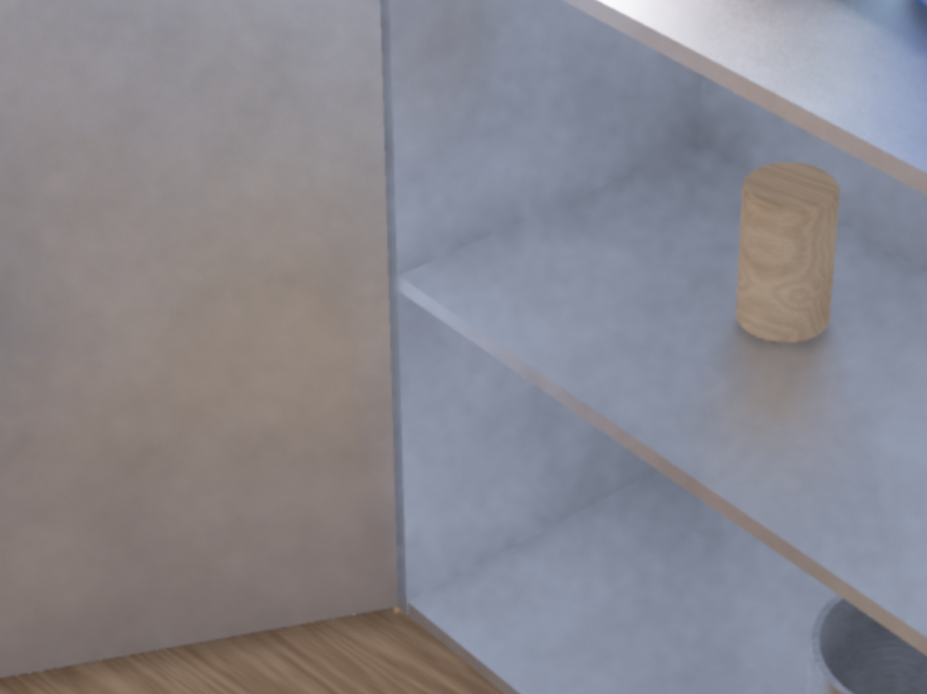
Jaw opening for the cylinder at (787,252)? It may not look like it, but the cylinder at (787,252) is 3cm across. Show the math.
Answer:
Actual size ≈ 3.0 cm (as stated)
No estimate is needed, so the answer is 3.0 cm.
